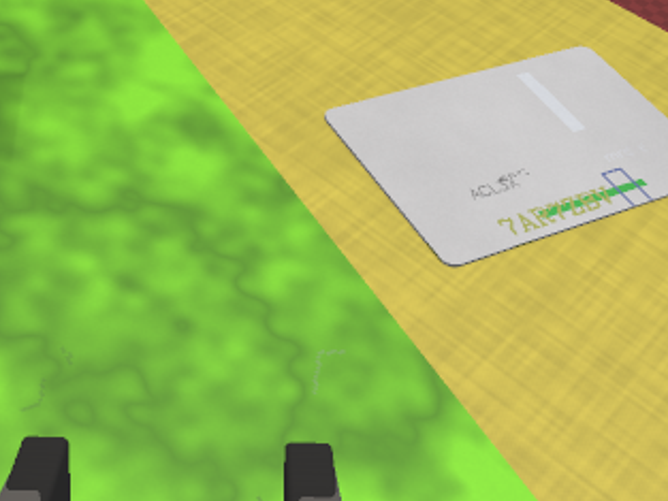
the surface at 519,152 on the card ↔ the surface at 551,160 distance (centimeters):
0.8
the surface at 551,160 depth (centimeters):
29.7
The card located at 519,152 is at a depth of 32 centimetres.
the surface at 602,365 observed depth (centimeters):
27.6
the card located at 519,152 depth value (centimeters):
32
